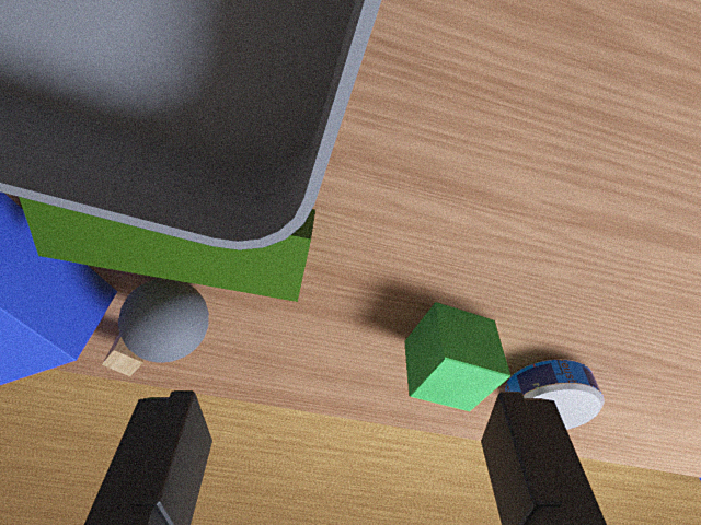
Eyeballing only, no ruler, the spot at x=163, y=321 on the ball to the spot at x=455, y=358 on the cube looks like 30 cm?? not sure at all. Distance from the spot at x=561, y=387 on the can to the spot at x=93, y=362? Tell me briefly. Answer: Somewhere around 46 cm.
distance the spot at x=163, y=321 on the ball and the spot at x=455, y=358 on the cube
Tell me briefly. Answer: I'd say 21.9 cm.
